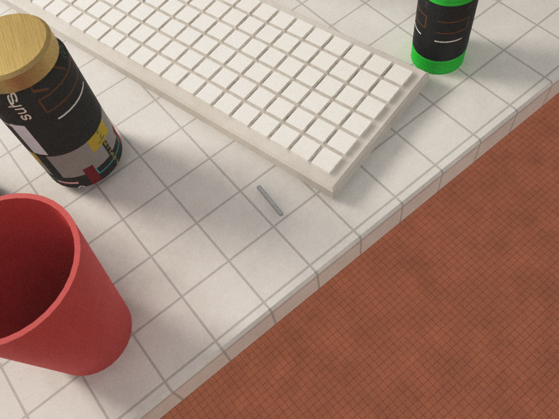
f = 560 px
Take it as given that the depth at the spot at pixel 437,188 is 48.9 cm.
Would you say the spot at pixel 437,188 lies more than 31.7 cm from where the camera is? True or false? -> True
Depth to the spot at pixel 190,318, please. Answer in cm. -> 42.9
